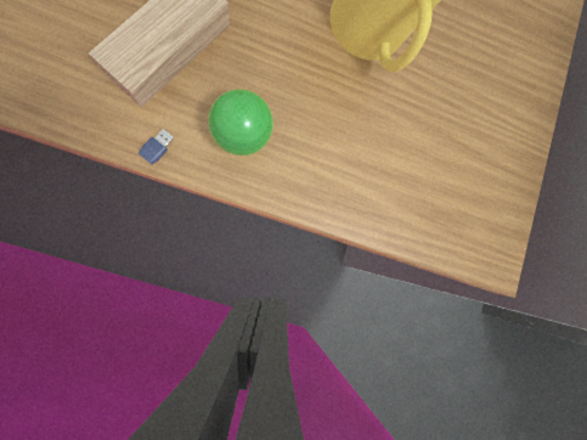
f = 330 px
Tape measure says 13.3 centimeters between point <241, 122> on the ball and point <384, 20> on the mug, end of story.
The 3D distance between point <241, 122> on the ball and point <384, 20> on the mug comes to 13.3 centimeters.
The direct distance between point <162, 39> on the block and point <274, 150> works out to 11.4 centimeters.
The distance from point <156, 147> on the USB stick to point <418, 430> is 112.4 centimeters.
